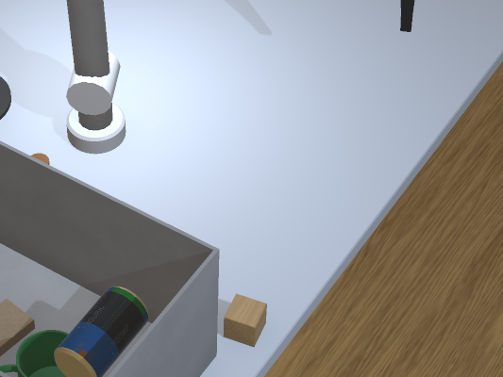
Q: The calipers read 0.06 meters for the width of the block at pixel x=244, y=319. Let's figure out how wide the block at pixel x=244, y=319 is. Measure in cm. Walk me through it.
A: True span = 6.0 cm, as given
Answer: 6.0 cm
